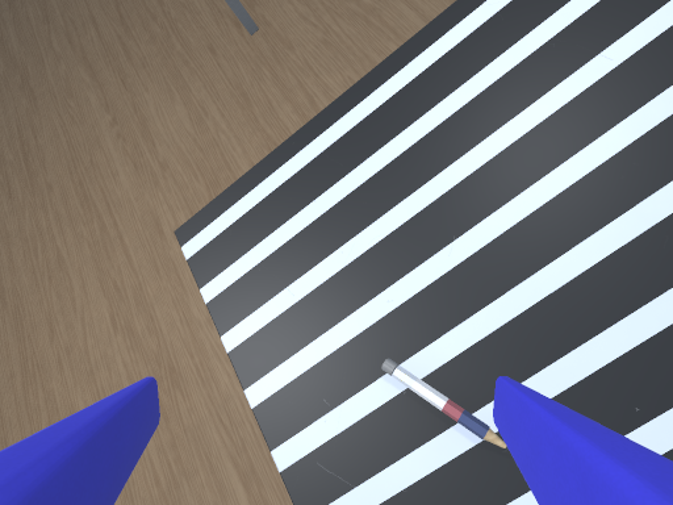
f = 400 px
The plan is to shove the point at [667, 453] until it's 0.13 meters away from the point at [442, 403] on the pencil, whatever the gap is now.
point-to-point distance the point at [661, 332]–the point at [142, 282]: 1.683 meters
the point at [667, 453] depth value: 0.252 meters
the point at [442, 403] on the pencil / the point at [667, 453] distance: 0.138 meters
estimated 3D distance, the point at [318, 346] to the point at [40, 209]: 2.207 meters
